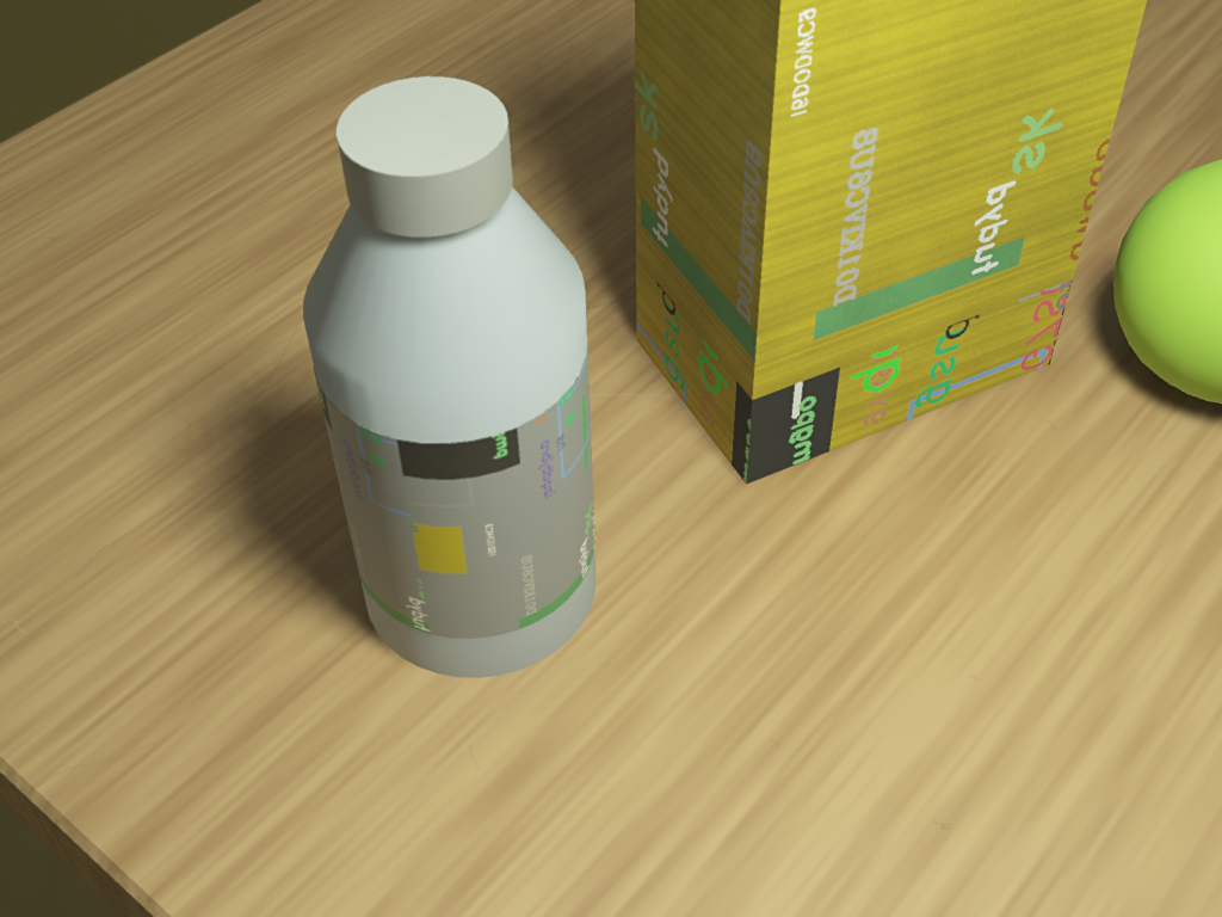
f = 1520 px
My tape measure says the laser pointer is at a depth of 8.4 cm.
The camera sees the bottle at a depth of 27.6 cm.
